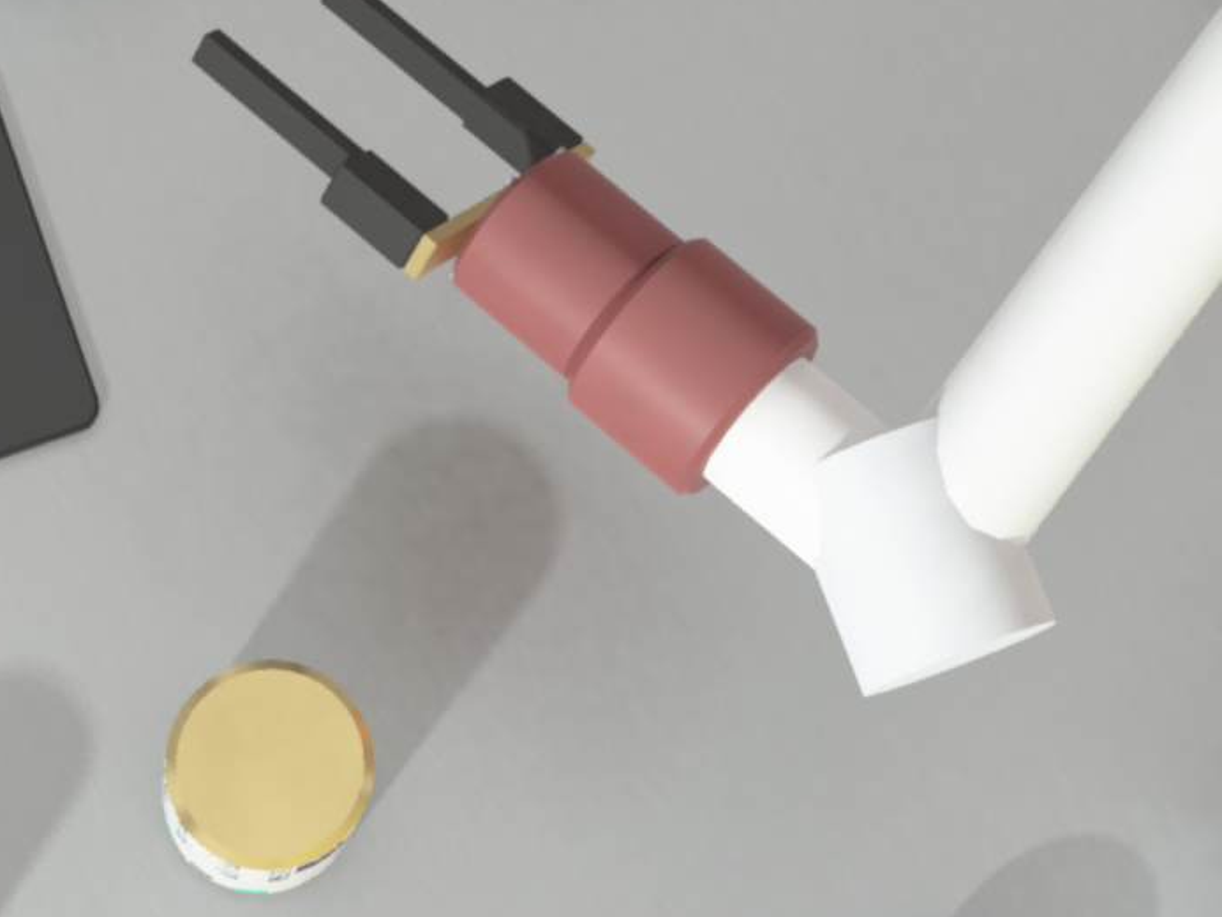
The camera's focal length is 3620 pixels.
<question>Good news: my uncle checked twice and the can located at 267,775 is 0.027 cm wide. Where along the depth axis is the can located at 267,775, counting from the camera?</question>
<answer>127 cm</answer>
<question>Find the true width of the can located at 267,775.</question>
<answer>About 7 cm, going by the photo. Is 0.027 cm a typo?</answer>
